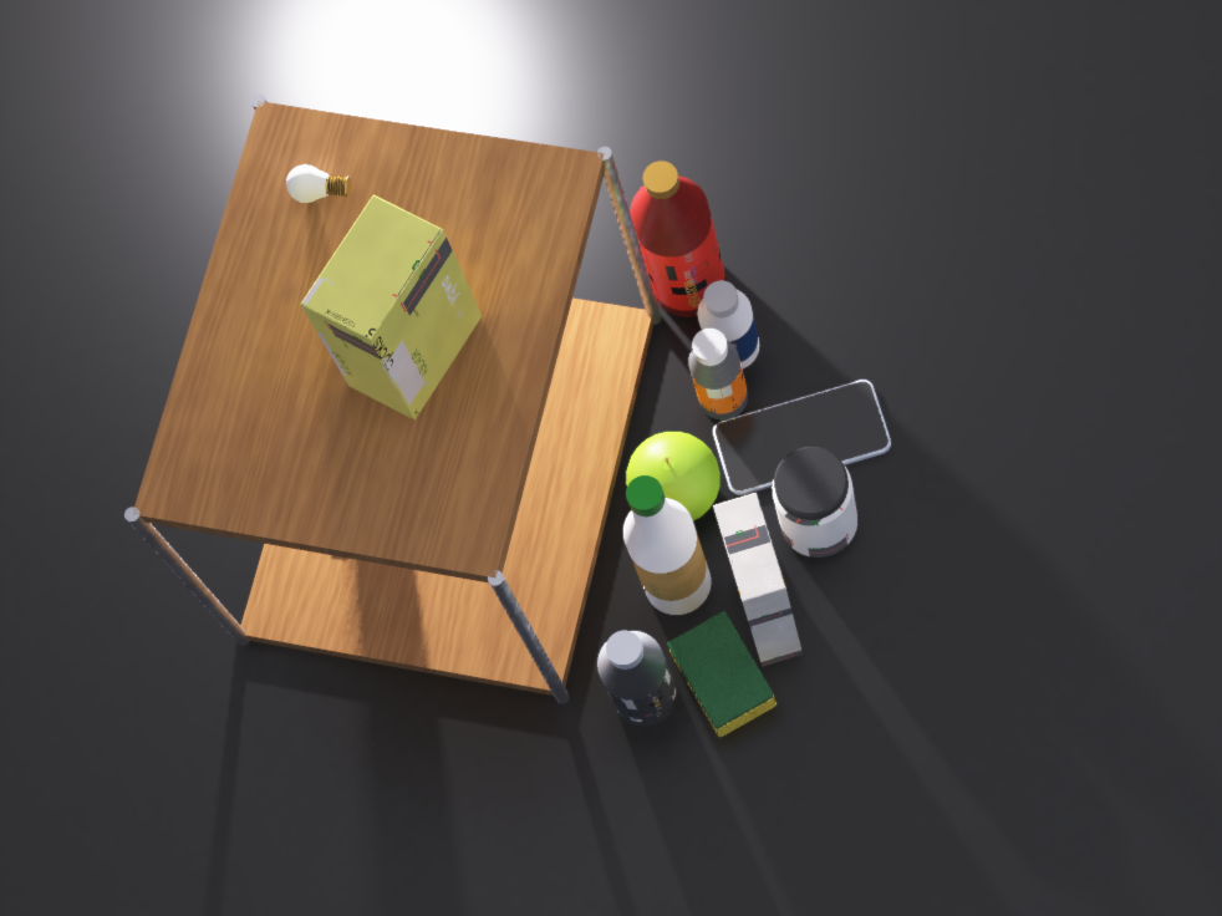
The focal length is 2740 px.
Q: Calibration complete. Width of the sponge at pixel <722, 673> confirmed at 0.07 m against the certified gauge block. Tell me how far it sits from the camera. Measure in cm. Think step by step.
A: Actual size = 7.0 cm (as stated)
Edge pixels: (692, 691), (751, 657)
Apparent size = √((751 - 692)² + (691 - 657)²) = 68 px
Depth = focal length × actual size / apparent size = 2740 × 7.0 / 68 = 282.1 cm
